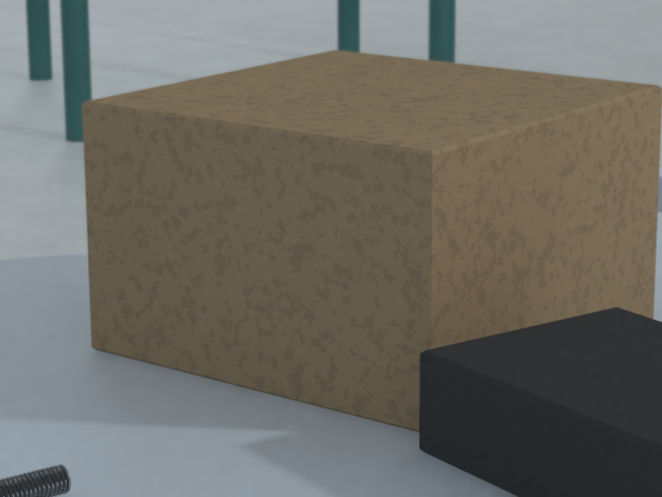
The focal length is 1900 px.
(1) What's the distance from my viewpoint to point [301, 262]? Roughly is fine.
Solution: around 0.42m
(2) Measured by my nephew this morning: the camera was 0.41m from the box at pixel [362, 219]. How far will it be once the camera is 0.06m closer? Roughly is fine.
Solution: 0.35m
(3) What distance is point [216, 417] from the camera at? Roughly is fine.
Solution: around 0.42m
